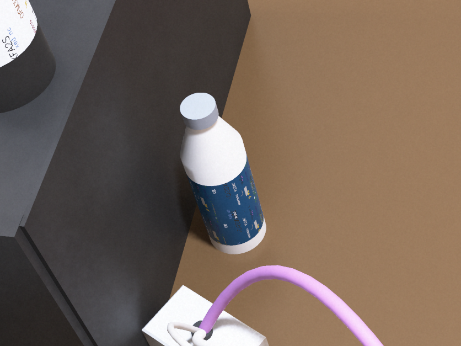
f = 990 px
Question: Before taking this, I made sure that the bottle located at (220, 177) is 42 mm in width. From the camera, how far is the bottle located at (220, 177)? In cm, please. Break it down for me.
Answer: True span = 4.2 cm (as stated)
Edges: (189, 183), (248, 162)
Span in the image = √((248 − 189)² + (183 − 162)²) = 63 px
Distance from the camera = focal length × true span / span in the image = 990 × 4.2 / 63 = 66.0 cm
